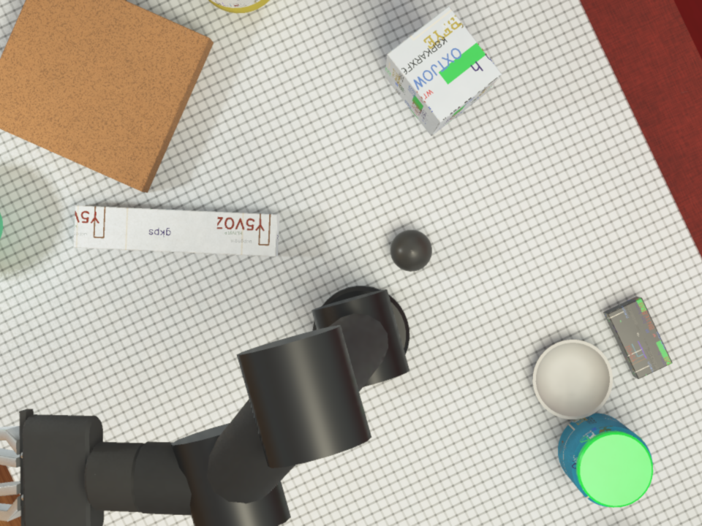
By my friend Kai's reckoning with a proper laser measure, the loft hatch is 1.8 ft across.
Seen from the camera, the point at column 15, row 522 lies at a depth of 5.5 ft.
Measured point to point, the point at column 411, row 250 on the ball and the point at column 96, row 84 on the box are 1.2 ft apart.
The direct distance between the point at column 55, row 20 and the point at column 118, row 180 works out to 0.6 ft.
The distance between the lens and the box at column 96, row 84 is 5.1 ft.
